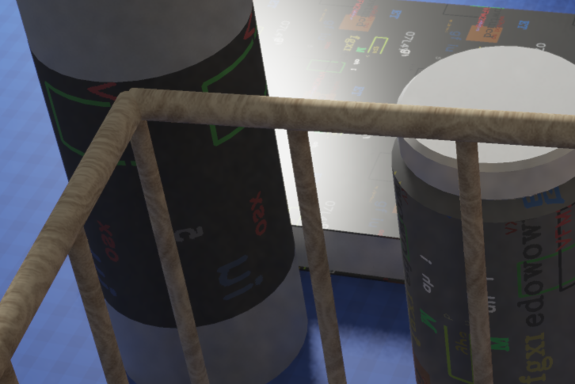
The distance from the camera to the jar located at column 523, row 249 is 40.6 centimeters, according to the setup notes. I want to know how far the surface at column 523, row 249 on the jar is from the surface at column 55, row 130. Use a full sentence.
From the surface at column 523, row 249 on the jar to the surface at column 55, row 130 it is 13.6 centimeters.
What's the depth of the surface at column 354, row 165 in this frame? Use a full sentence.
The camera is separated from the surface at column 354, row 165 by 53.8 centimeters.
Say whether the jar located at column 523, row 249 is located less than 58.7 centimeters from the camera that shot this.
Yes.
